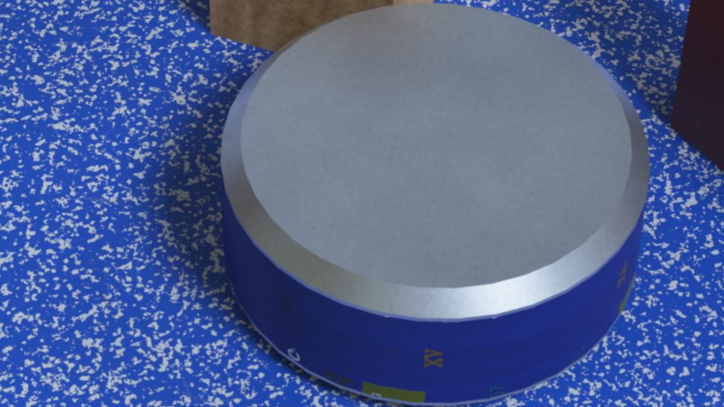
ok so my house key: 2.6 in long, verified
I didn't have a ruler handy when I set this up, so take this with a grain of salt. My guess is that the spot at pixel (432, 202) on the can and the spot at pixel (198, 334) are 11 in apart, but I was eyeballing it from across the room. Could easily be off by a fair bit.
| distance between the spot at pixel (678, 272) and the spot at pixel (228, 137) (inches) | 3.9 |
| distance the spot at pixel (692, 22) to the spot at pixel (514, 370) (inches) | 3.4 |
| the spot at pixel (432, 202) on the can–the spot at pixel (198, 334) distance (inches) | 2.3 |
